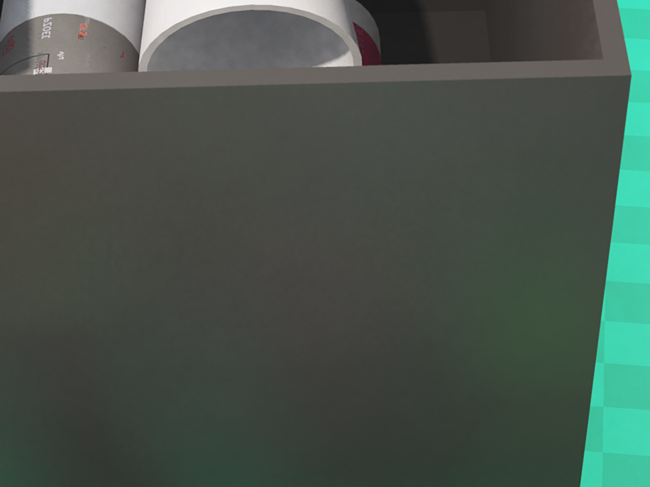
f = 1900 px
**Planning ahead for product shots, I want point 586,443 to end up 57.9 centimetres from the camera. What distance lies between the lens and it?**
67.3 centimetres

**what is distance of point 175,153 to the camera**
49.4 centimetres

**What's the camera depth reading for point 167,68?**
69 centimetres

